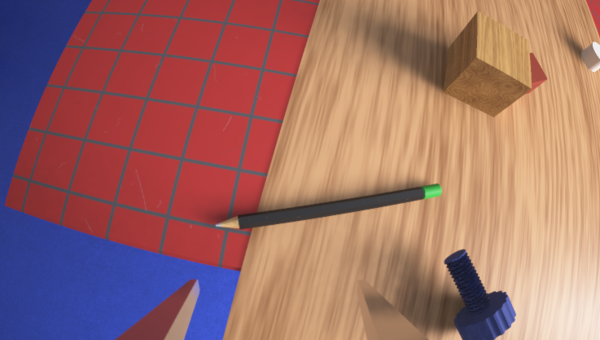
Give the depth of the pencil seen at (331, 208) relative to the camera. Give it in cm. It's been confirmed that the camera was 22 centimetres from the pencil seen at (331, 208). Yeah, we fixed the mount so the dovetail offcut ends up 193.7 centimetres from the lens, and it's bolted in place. 22 centimetres
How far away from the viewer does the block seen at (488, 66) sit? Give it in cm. ~22 centimetres
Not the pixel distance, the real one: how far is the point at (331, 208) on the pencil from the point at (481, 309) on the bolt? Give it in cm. ~12.6 centimetres
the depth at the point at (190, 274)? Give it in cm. ~95.3 centimetres
